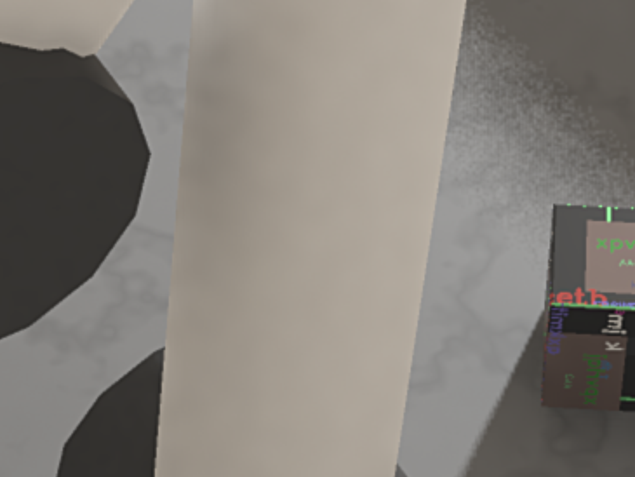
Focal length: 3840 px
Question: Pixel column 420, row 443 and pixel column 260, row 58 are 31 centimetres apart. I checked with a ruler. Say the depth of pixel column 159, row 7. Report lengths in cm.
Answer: 120.2 centimetres.

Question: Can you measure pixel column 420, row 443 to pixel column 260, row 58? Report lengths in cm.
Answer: 31 centimetres.

